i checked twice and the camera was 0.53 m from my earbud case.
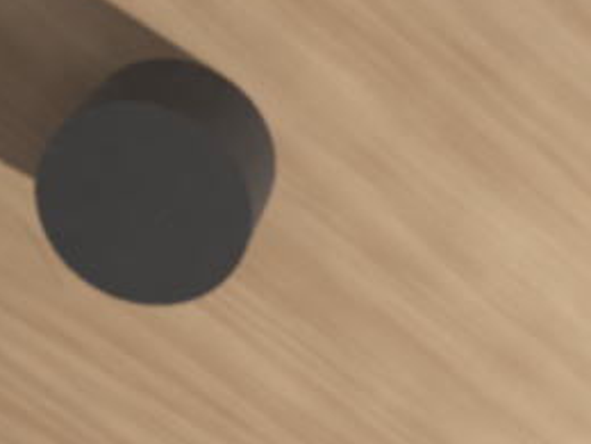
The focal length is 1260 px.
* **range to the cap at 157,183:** 0.215 m
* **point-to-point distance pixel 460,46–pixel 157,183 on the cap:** 0.057 m
